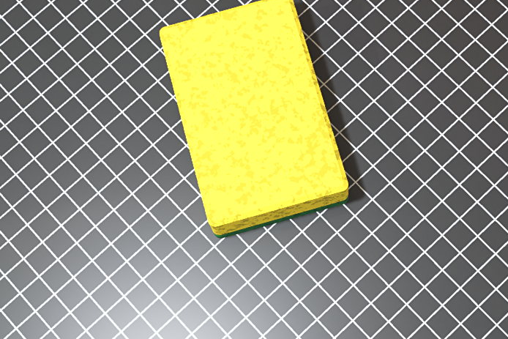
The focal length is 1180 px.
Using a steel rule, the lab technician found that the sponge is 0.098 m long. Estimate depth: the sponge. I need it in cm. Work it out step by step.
True size ~ 9.8 cm (your figure)
Endpoints: (225, 10), (283, 220)
Size in the image = sqrt((283 - 225)**2 + (220 - 10)**2) = 218 px
Distance = focal length * true size / size in the image = 1180 * 9.8 / 218 = 53.0 cm
